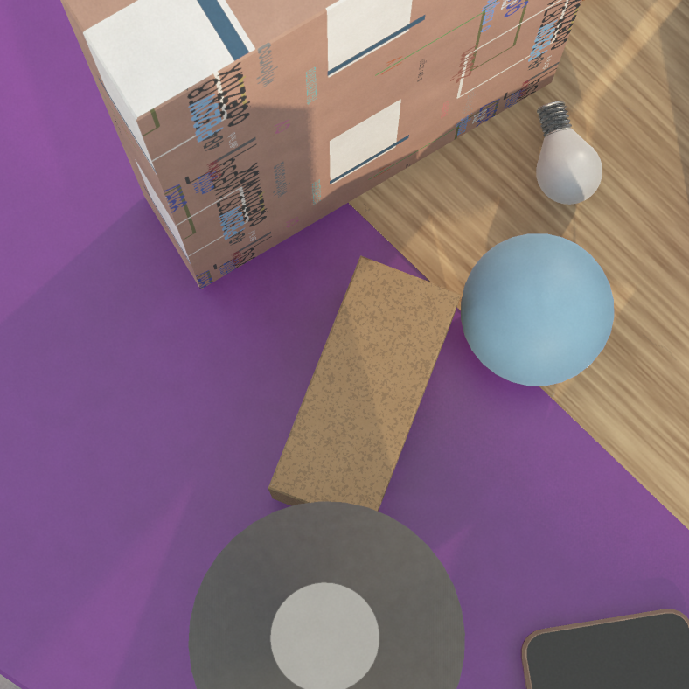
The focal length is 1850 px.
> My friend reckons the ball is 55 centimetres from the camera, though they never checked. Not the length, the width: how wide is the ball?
6.5 centimetres
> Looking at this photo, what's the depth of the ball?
77.3 centimetres
